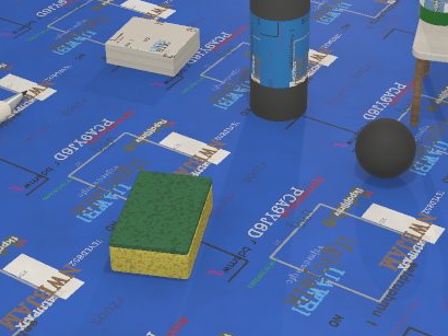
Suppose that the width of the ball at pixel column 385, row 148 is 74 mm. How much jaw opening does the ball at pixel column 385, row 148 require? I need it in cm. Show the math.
Actual span = 7.4 cm, as given
There's nothing to calculate: the width is 7.4 cm.
